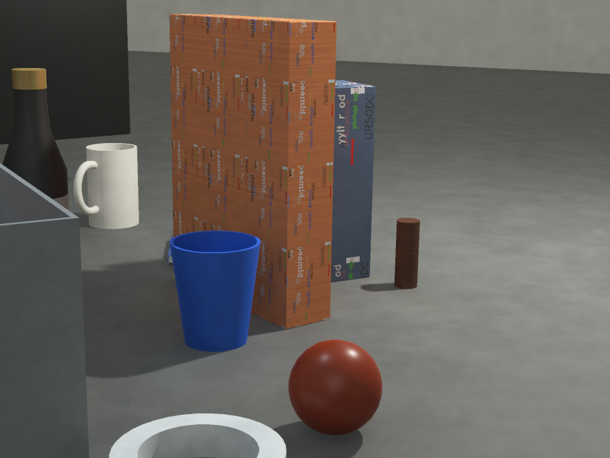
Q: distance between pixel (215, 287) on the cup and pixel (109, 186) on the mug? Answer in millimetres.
477 millimetres
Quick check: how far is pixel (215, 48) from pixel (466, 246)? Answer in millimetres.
443 millimetres
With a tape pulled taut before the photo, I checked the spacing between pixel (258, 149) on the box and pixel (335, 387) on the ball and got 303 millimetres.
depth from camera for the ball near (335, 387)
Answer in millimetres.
645 millimetres
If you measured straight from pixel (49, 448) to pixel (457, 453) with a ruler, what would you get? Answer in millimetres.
266 millimetres
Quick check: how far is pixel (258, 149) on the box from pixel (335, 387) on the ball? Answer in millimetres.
303 millimetres
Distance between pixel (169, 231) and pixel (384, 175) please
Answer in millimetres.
515 millimetres
